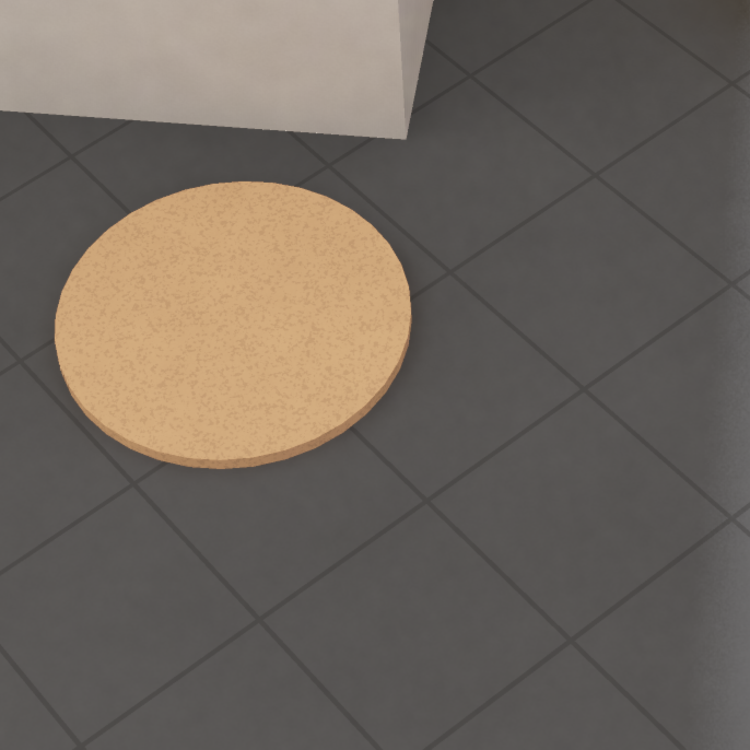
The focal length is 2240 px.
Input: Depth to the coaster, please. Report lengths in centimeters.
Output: 60.6 cm
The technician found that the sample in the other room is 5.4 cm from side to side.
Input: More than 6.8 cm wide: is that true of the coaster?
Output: yes
